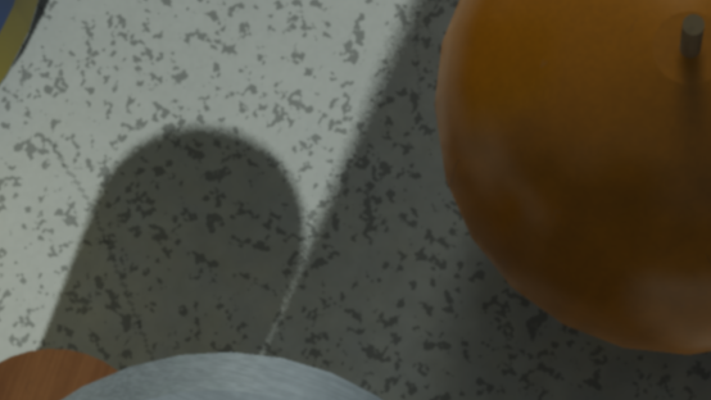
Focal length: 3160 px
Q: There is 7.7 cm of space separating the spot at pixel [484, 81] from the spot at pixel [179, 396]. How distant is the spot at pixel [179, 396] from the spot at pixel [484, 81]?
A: 7.7 cm.
